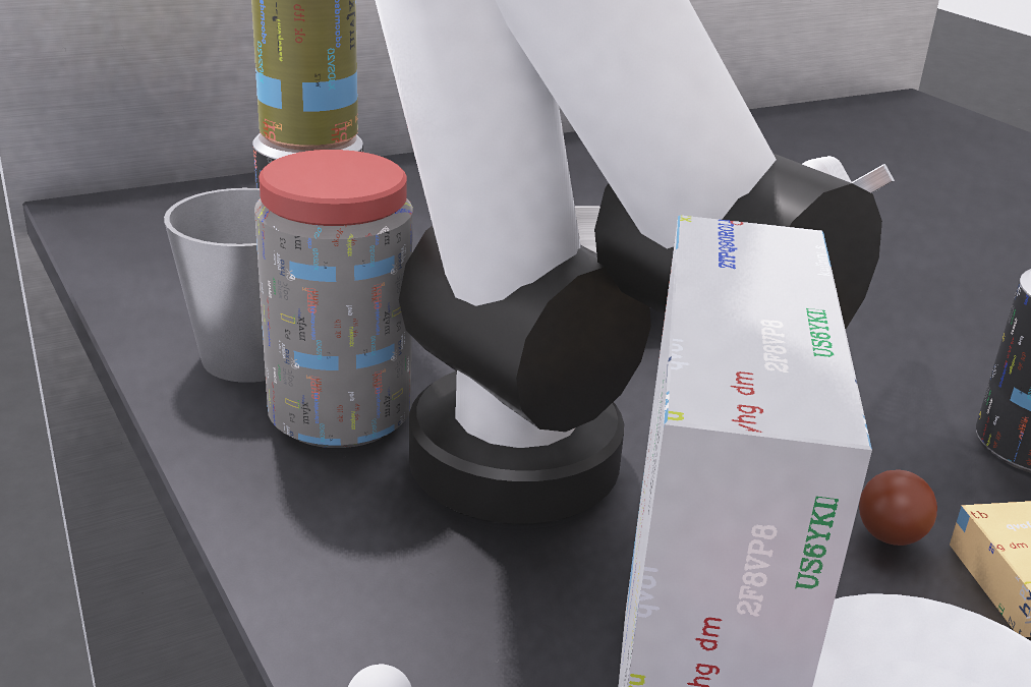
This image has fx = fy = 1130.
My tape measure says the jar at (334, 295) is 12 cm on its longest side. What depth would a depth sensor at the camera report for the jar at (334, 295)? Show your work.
Actual span = 12.0 cm (your figure)
Endpoints: (333, 150), (333, 447)
Span in the image = 447 - 150 = 297 px
Depth = focal length * actual span / span in the image = 1130 * 12.0 / 297 = 45.7 cm
